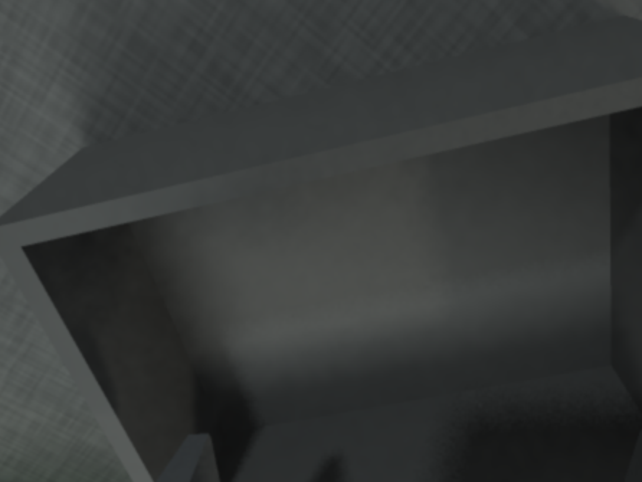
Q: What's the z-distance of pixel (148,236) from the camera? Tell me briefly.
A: It's roughly 12.7 centimetres from the lens.
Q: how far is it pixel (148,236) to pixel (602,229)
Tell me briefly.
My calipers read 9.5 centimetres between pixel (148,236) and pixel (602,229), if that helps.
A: Straight line: 9.5 centimetres.
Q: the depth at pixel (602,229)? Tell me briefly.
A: The camera is 12.3 centimetres from pixel (602,229).
